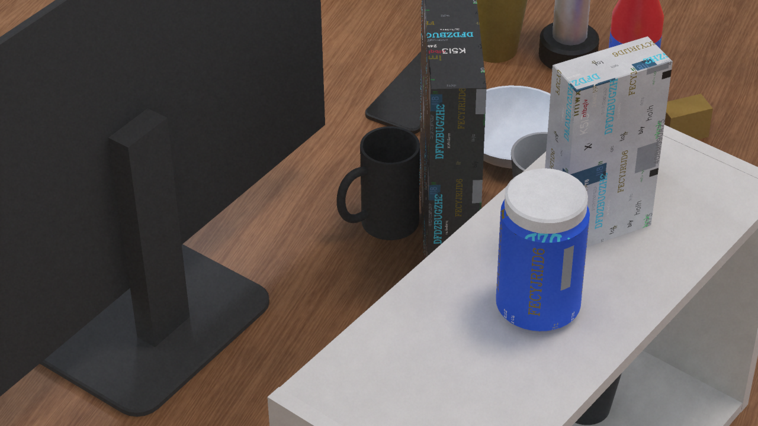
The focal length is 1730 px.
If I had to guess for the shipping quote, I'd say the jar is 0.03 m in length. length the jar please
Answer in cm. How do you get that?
Depth ≈ 139.0 cm
Opposite edges: (537, 331), (547, 168)
Size in pixels = √((547 - 537)² + (331 - 168)²) = 163 px
Actual size = depth · size in pixels / focal length = 139.0 · 163 / 1730 = 13.1 cm
